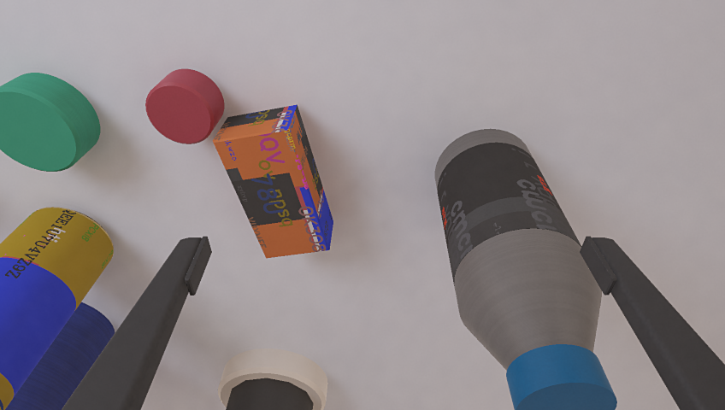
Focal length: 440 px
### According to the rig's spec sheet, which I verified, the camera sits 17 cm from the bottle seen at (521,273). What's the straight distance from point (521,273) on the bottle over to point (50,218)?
approximately 29.4 cm

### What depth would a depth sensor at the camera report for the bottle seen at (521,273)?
17 cm

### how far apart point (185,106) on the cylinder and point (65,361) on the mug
approximately 23.9 cm

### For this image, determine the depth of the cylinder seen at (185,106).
approximately 23.1 cm

